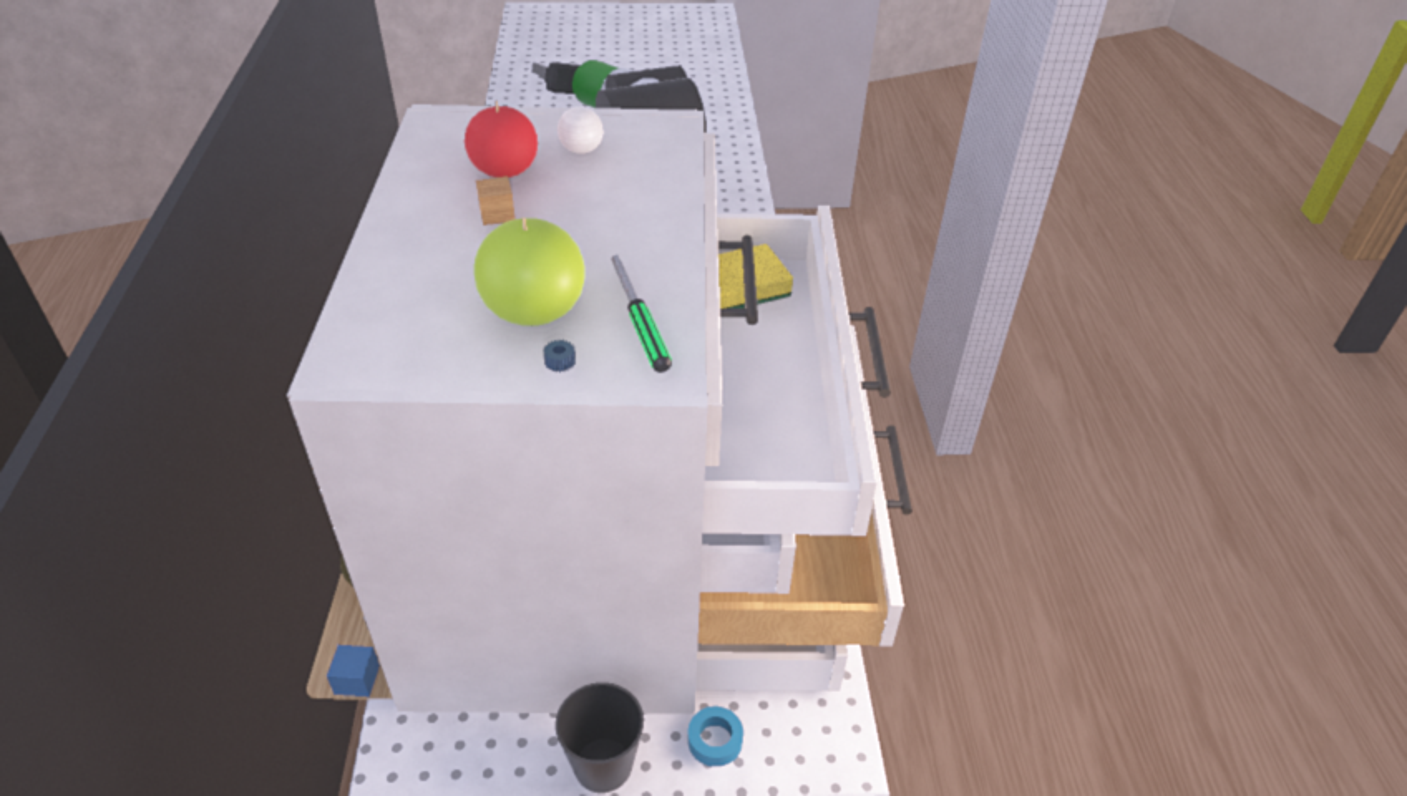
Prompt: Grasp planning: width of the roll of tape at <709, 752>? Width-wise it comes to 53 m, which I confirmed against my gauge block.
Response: It looks closer to 53 millimetres, so I'd double-check that 53 m.

